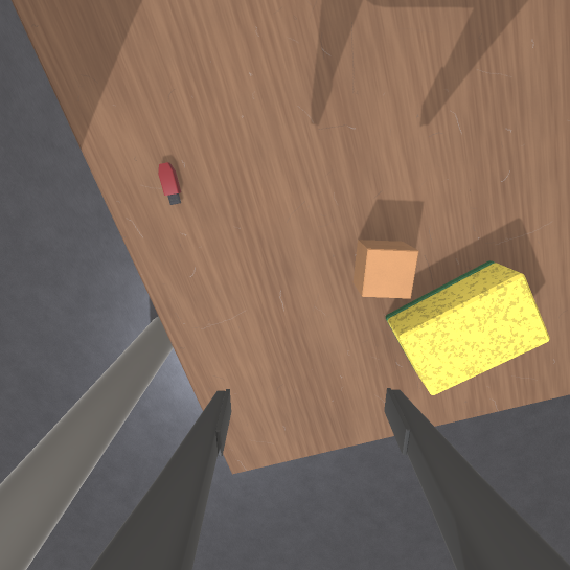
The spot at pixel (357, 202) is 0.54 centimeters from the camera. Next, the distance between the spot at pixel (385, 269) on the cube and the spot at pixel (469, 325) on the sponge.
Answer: 7.2 centimeters
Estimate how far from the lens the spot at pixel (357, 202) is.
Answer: About 24.4 centimeters, going by the photo. Is 0.54 centimeters a typo?
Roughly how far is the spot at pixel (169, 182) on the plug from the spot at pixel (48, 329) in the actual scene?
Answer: 95.2 centimeters
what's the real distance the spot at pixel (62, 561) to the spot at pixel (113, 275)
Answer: 119 centimeters
